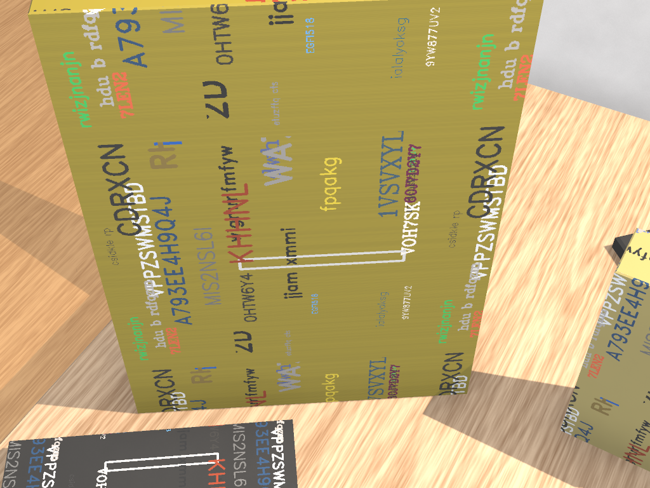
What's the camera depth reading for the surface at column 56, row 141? 204.2 cm
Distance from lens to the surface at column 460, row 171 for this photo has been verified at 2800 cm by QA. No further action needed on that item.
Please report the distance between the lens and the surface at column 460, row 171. I think there's been a mix-up: it looks like 44.9 cm, not 2800 cm.
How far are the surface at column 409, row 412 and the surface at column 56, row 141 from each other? 163 cm
